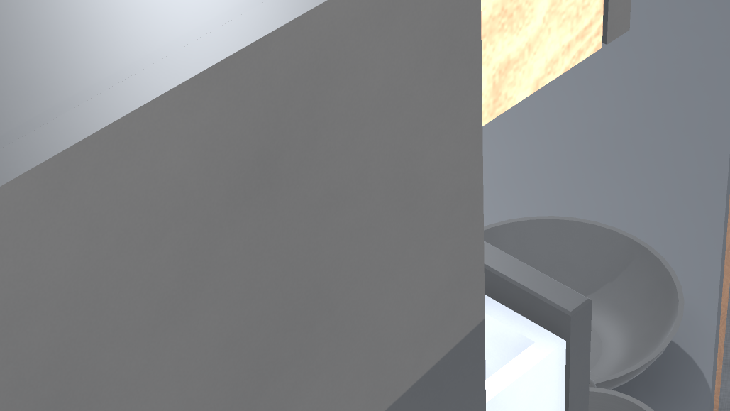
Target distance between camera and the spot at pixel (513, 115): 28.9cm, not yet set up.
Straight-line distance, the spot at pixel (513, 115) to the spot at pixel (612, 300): 20.9cm.
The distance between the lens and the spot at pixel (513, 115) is 127.6cm.
